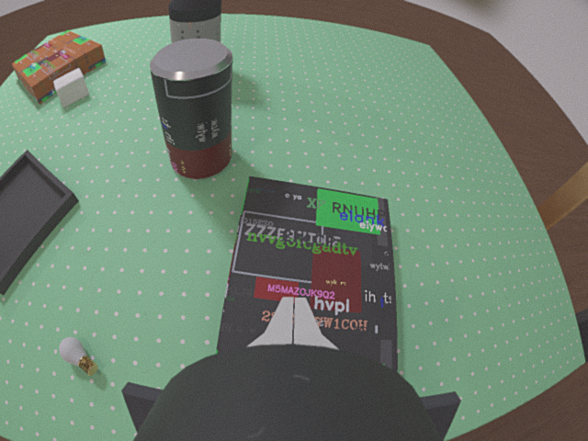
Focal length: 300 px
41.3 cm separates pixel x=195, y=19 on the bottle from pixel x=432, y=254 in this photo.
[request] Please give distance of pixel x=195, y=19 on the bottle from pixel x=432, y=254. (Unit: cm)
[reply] 41.3 cm
